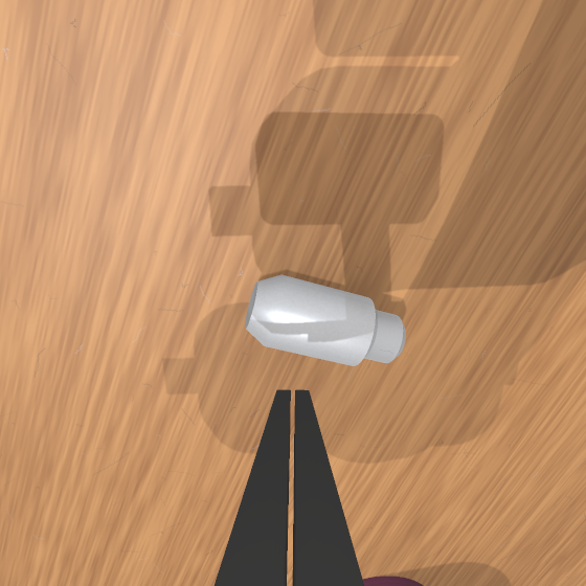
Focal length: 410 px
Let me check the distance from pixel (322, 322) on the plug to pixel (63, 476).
It comes to 5 inches.

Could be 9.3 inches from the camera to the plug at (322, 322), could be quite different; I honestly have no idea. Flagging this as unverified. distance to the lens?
Looks like 4.9 inches.

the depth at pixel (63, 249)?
The depth is 5.1 inches.

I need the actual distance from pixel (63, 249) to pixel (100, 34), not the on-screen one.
~2.5 inches

